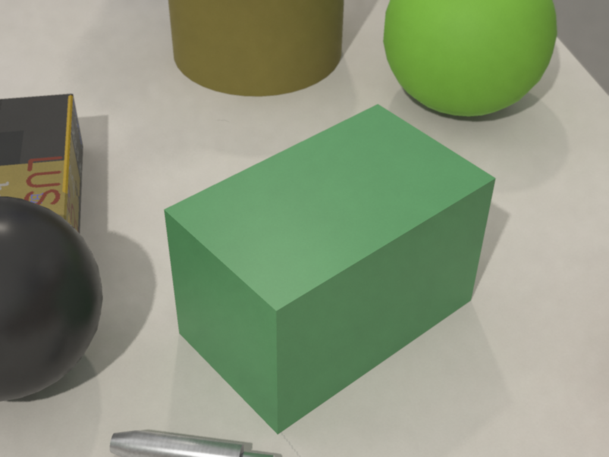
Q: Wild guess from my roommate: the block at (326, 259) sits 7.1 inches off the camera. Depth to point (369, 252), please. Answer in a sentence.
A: Point (369, 252) sits about 10.6 inches away.
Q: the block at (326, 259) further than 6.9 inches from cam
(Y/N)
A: Y
